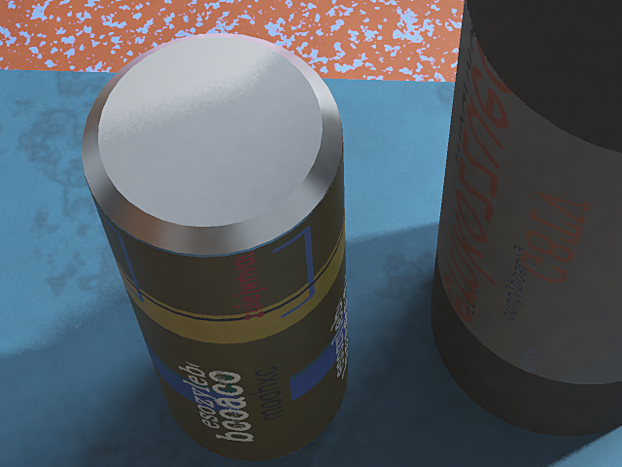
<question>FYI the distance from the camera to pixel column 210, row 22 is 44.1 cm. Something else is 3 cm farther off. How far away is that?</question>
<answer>47.1 cm</answer>
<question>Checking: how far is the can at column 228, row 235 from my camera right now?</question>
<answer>25.2 cm</answer>
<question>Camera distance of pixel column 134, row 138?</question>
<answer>26.1 cm</answer>
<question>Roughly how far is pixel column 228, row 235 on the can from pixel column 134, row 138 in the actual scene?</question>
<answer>2.9 cm</answer>
